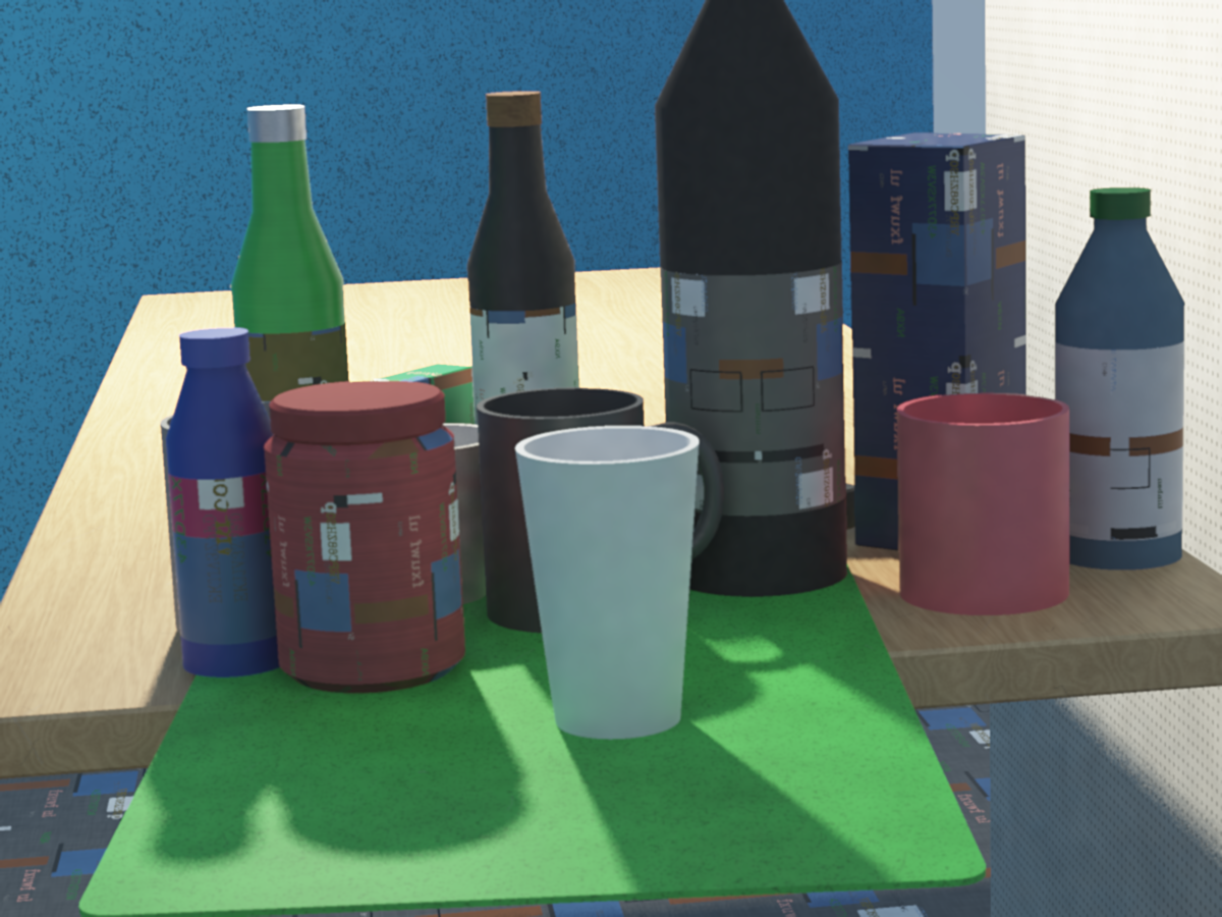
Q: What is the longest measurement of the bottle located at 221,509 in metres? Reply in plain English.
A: I'd say 0.153 m.
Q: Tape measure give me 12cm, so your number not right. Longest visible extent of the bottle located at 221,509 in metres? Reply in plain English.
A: It's 0.12 m, as stated.
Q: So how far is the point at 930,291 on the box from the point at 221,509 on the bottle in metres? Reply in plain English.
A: It comes to 0.298 m.
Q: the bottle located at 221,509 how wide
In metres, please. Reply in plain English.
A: 0.033 m wide.
